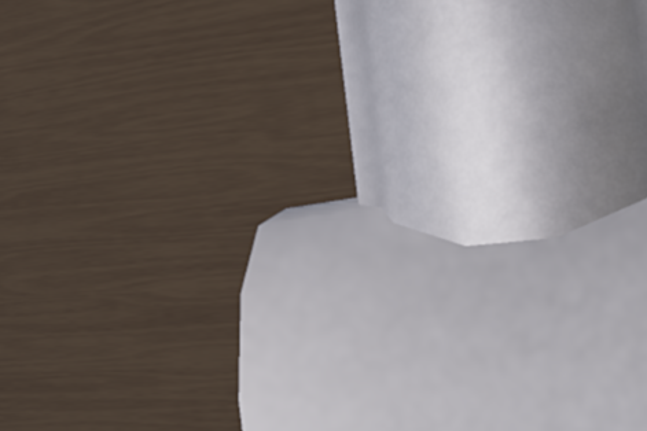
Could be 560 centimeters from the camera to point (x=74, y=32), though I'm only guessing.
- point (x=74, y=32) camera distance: 477 centimeters.
